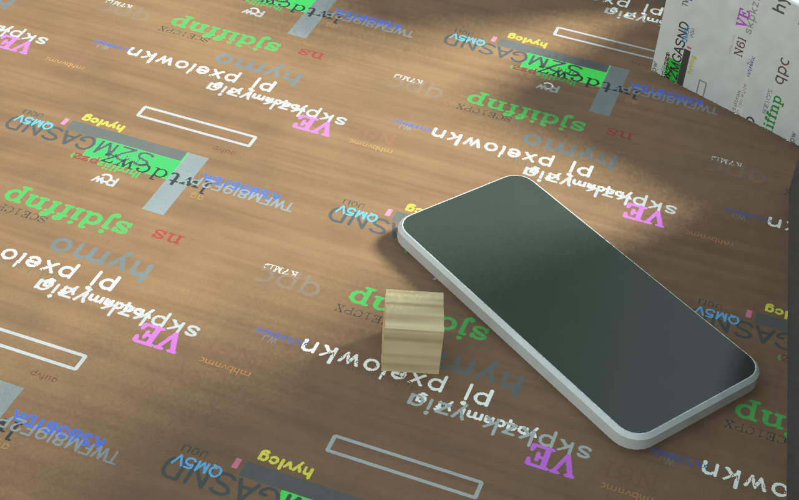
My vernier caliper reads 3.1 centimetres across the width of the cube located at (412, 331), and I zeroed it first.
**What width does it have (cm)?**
3.1

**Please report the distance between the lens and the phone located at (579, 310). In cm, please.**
80.5

